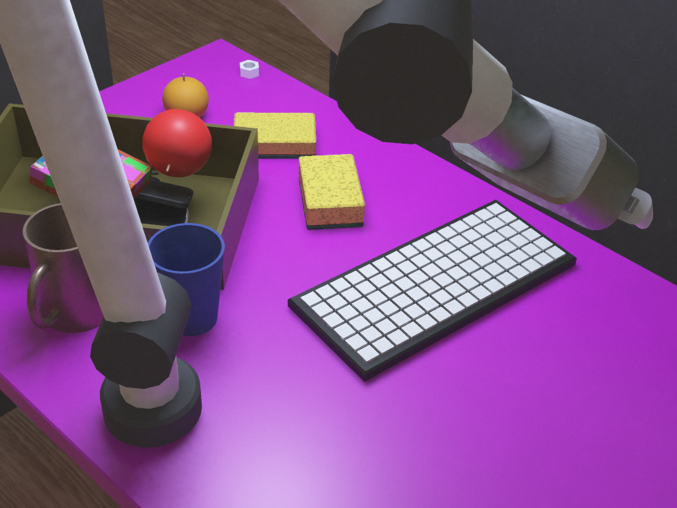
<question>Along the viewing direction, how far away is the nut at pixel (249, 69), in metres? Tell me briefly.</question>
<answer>That's 1.386 m.</answer>
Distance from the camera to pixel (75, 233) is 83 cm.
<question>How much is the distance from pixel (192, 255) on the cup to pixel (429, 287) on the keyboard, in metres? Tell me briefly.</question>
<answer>0.269 m</answer>
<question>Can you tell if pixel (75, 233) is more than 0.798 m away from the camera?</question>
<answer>Yep.</answer>
